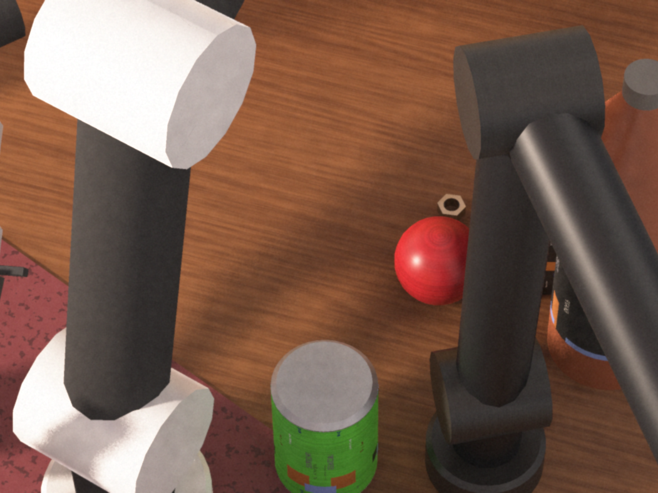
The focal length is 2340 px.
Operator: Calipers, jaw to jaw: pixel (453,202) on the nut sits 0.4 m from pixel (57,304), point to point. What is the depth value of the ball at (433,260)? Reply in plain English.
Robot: The camera is 2.18 m from the ball at (433,260).
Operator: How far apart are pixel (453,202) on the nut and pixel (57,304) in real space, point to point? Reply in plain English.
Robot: Straight line: 0.4 m.
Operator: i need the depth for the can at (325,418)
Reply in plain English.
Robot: The camera is 2 m from the can at (325,418).
